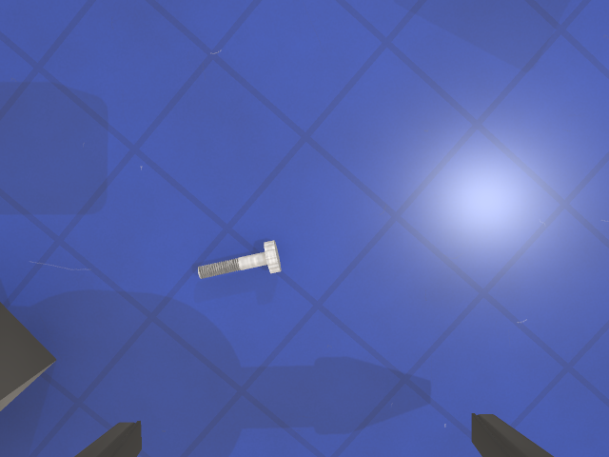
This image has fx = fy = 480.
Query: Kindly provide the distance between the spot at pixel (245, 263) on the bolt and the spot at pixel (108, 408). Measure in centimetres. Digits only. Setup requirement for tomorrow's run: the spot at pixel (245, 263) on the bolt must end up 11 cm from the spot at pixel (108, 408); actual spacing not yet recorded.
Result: 8.2
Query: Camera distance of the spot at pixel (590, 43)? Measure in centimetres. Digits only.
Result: 17.8
